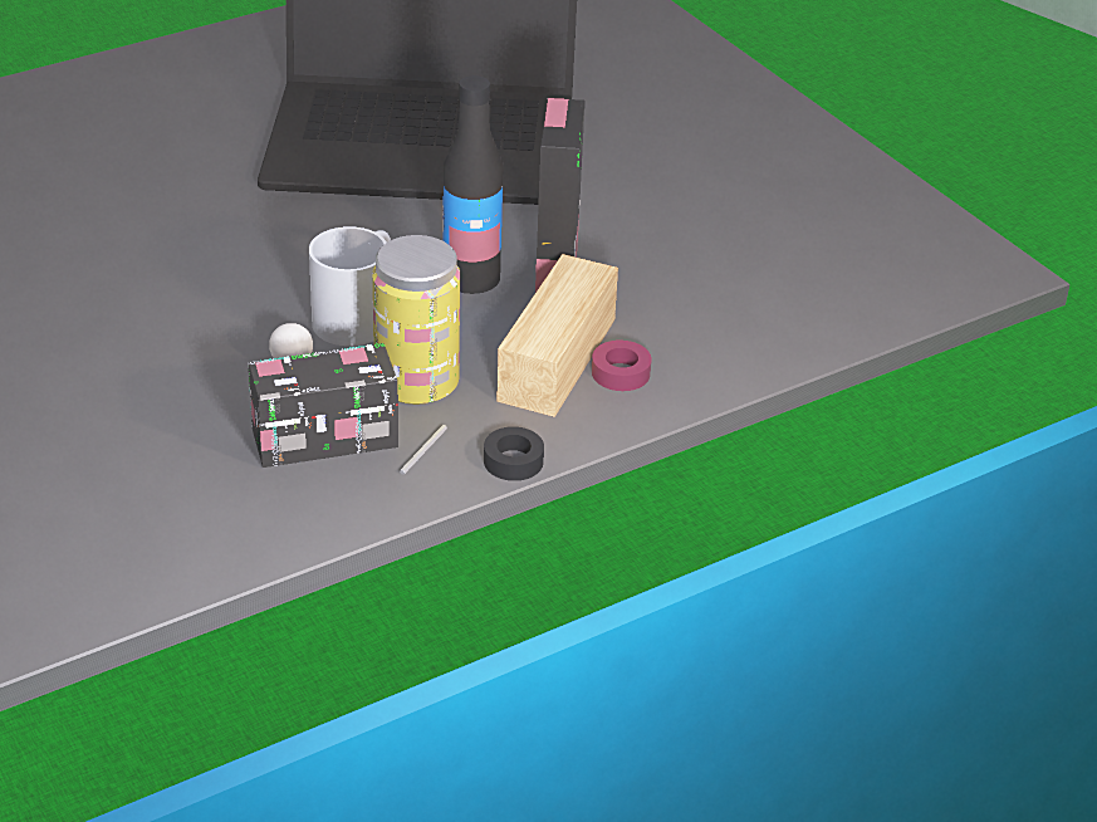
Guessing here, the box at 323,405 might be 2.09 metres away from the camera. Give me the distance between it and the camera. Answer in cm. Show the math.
Actual size: about 13.4 cm
Edges: (251, 415), (397, 394)
Apparent size = sqrt((397 - 251)^2 + (415 - 394)^2) = 148 px
Focal length: about 2090 px
Distance from the camera = focal length * actual size / apparent size = 2090 * 13.4 / 148 = 189.2 cm
